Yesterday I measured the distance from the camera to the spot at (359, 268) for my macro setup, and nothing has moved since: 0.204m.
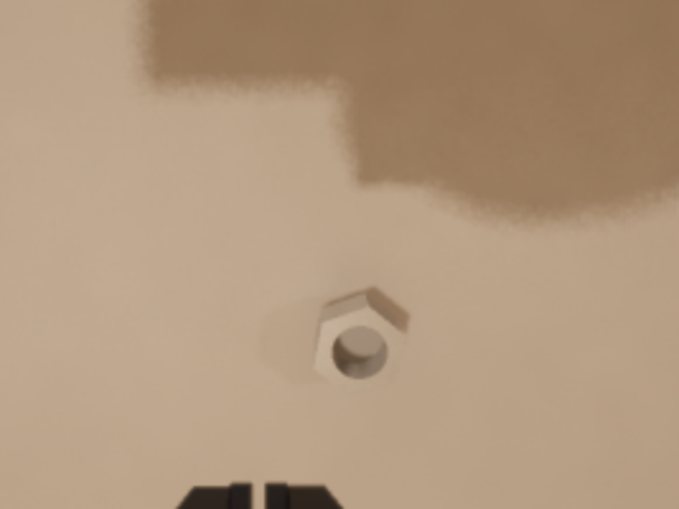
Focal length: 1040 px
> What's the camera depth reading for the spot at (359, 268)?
0.204m
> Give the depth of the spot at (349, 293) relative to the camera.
0.205m
